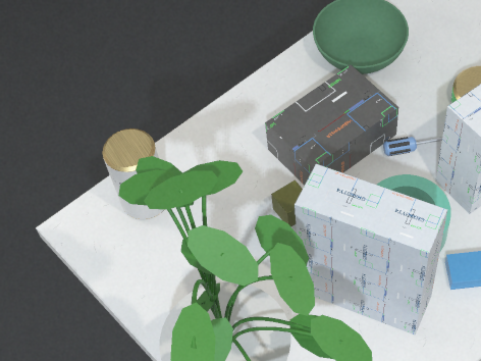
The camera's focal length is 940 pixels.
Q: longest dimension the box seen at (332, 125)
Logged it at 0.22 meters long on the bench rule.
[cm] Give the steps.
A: Real size ≈ 22.0 cm, as given
So the length is 22.0 cm.
